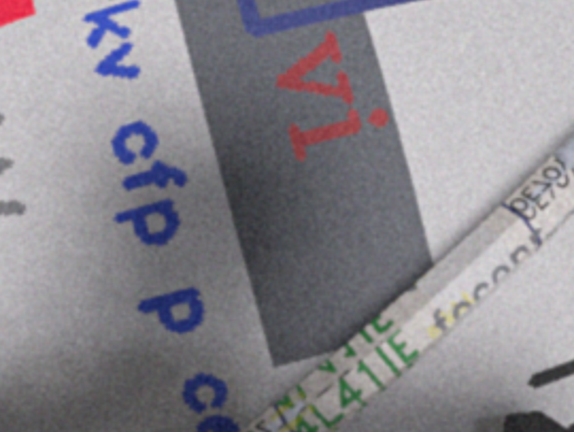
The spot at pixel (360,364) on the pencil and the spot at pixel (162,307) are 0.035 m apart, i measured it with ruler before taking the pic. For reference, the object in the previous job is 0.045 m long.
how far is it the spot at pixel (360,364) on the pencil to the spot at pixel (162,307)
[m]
0.035 m
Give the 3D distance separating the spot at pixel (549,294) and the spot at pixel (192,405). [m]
0.068 m
